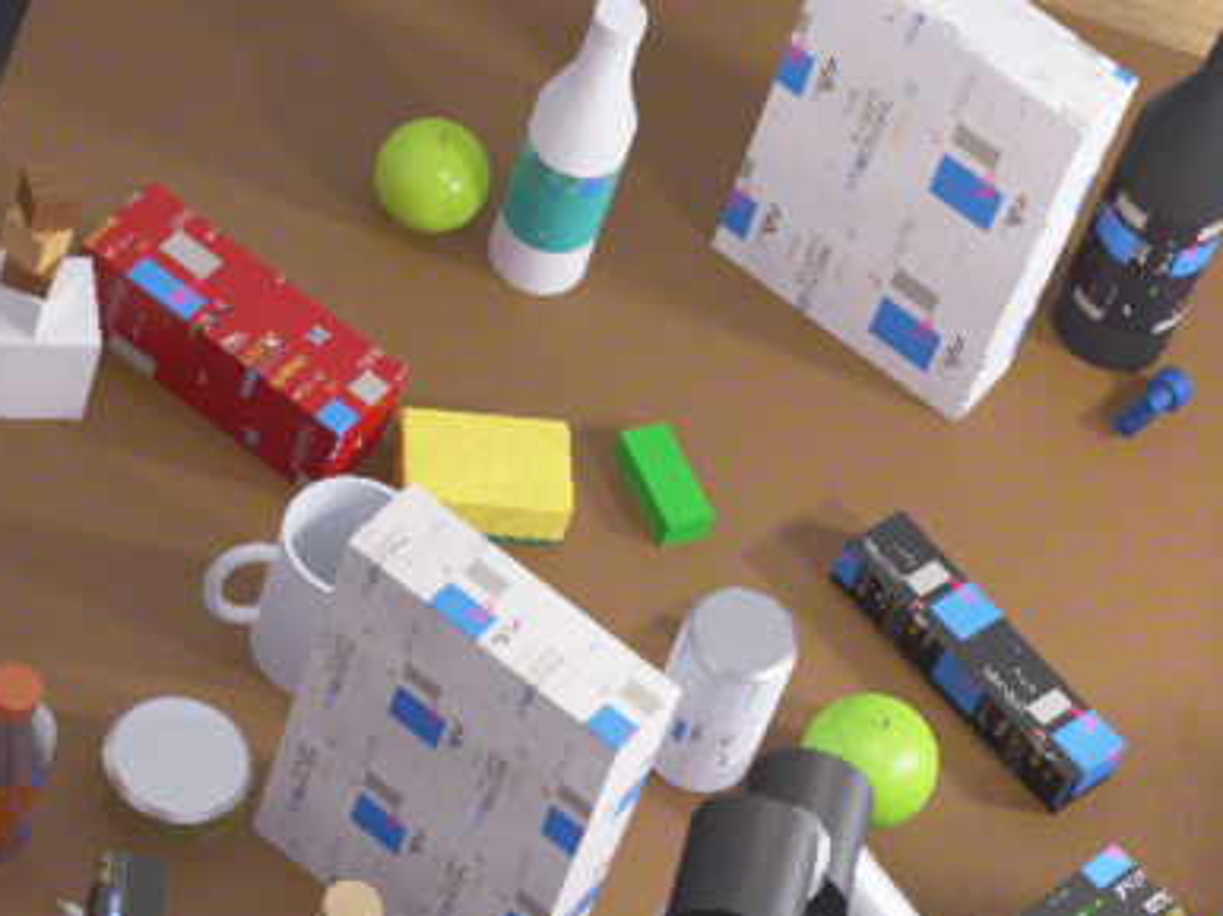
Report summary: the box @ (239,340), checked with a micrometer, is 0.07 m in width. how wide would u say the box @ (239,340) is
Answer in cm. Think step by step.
True span = 7.0 cm (from the question)
There's nothing to calculate: the width is 7.0 cm.
